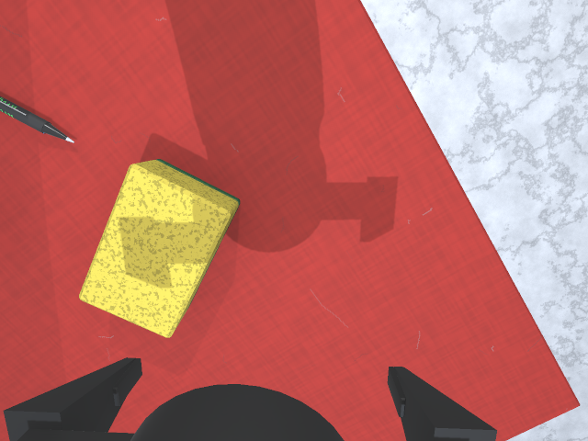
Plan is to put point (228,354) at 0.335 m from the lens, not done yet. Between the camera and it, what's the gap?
About 0.243 m
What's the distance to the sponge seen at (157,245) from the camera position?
About 0.182 m
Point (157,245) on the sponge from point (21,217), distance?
About 0.111 m
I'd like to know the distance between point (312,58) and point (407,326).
About 0.191 m
